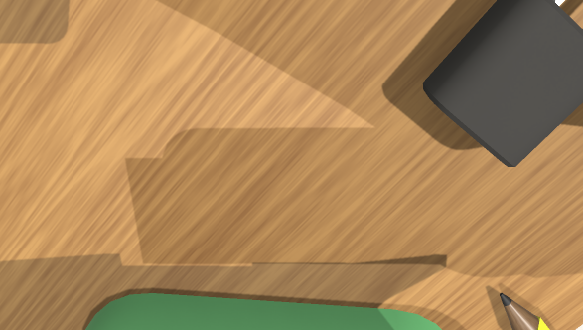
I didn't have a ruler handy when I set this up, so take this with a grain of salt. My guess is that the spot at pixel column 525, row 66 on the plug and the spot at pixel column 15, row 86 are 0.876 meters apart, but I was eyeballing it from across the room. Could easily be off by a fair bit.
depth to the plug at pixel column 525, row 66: 0.121 meters
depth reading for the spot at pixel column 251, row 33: 0.147 meters
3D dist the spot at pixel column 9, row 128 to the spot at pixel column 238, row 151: 0.07 meters
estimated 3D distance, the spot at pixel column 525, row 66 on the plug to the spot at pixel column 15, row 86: 0.142 meters
